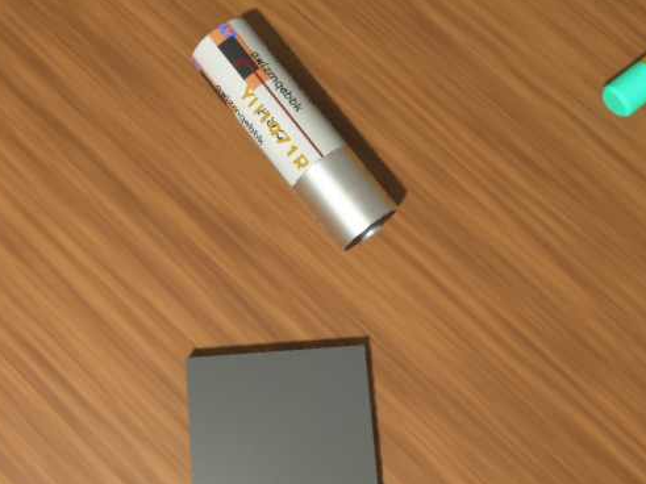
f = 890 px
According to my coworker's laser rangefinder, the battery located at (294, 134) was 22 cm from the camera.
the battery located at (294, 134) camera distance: 22 cm
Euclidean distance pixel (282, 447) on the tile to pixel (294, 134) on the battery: 8 cm
